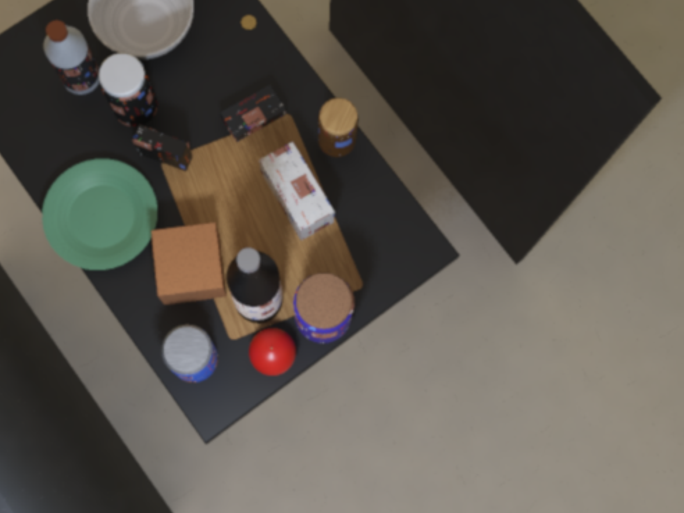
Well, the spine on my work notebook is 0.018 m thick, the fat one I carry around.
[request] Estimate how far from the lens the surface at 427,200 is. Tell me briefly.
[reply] The depth is 2.79 m.
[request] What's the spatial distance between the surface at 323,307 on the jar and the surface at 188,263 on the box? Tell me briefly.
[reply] Around 0.23 m.
